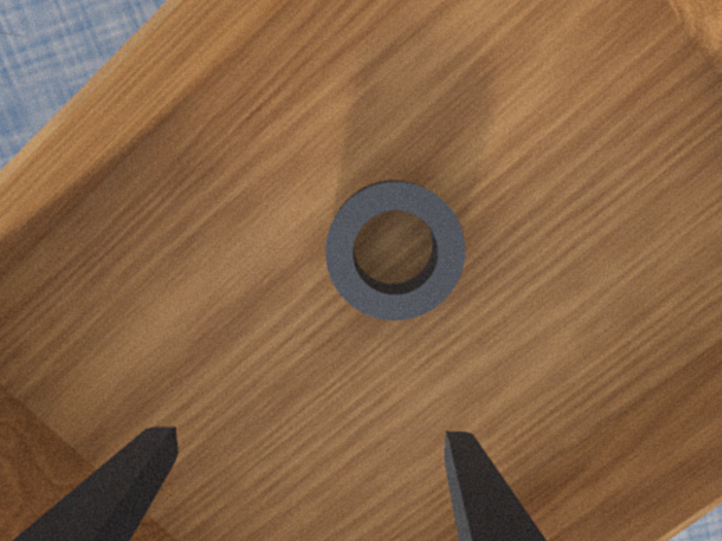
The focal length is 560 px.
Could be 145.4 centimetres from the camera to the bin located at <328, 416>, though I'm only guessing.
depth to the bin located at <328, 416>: 24.1 centimetres.
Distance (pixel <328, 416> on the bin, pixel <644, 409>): 13.6 centimetres.
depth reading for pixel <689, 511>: 17.9 centimetres.
